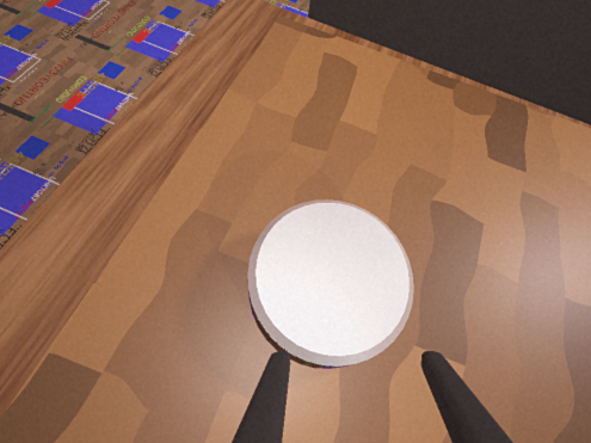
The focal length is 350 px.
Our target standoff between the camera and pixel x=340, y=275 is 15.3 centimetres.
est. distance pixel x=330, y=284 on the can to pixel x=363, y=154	11.6 centimetres.
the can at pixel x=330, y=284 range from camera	17.2 centimetres.
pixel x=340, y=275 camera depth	17.4 centimetres.
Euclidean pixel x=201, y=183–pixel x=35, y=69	116.3 centimetres.
